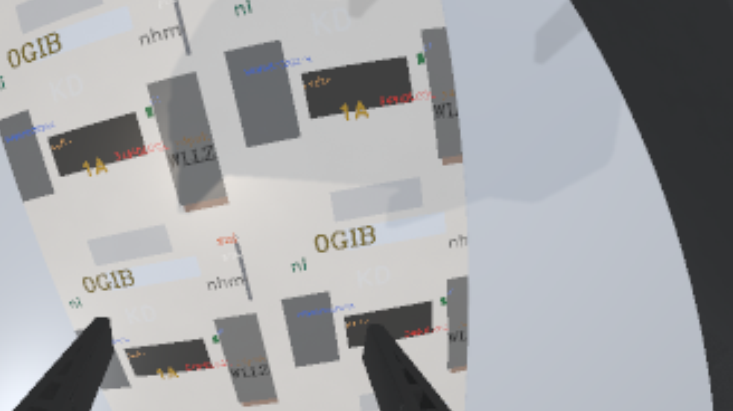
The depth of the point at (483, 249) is 23.9 cm.
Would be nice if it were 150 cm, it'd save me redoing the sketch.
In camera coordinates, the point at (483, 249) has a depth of 23.9 cm.
